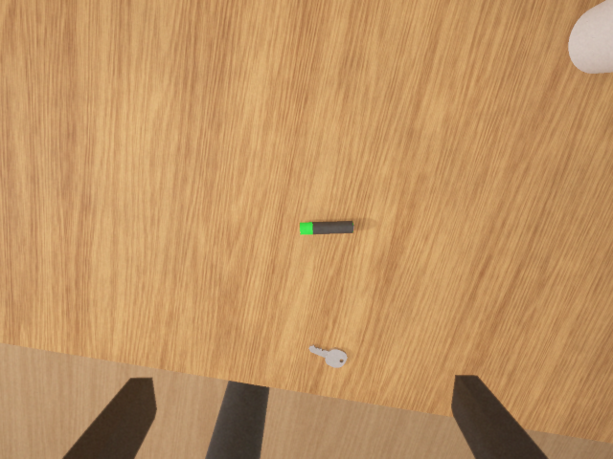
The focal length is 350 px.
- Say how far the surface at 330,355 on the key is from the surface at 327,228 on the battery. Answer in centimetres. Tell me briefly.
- Just about 13 centimeters.
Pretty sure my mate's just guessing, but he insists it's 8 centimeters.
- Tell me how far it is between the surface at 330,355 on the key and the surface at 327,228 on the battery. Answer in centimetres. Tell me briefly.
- I'd say 13 centimeters.
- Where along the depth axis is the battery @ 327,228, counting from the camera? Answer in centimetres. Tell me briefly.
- It's about 28 centimeters away.
